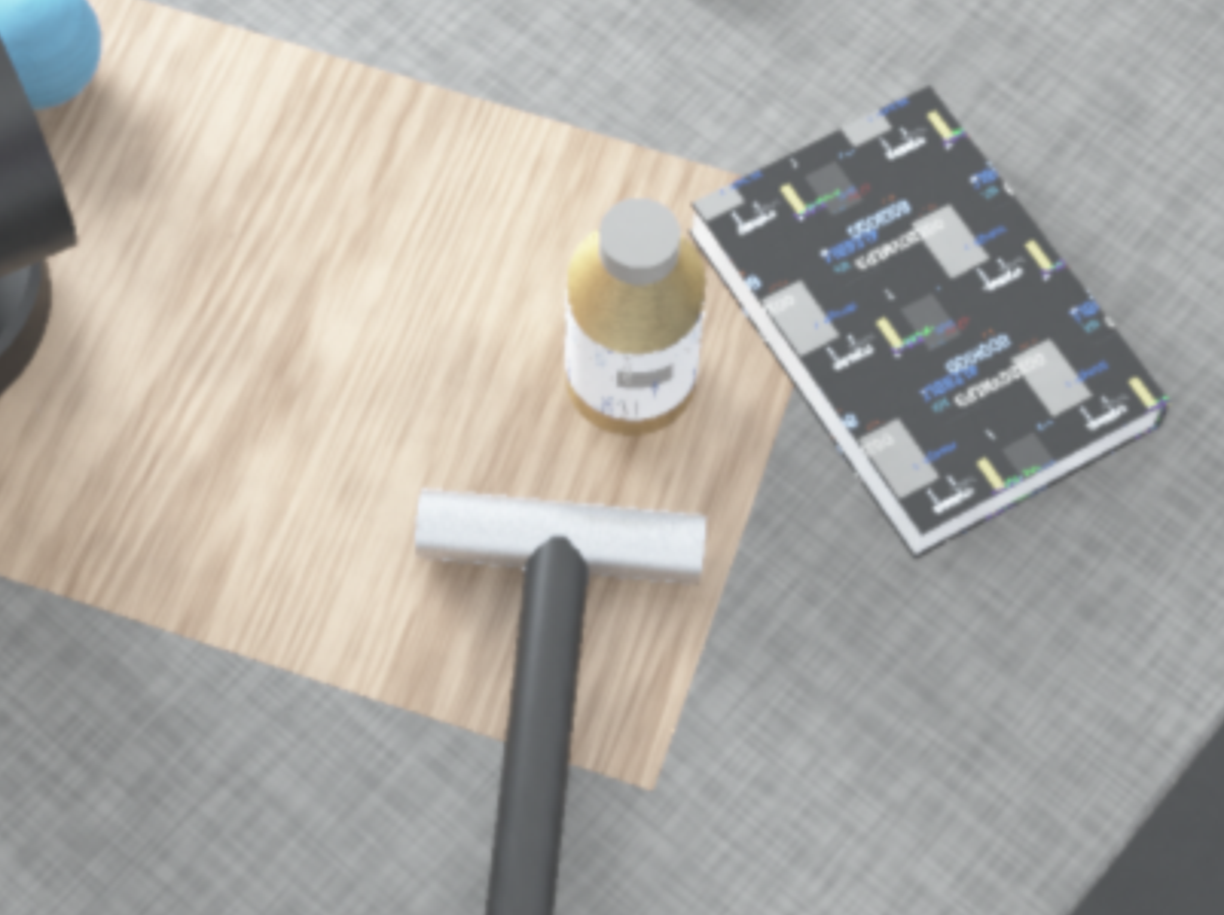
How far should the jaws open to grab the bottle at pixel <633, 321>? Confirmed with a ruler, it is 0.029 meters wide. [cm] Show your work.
Physical size = 2.9 cm (as stated)
No estimate is needed, so the answer is 2.9 cm.
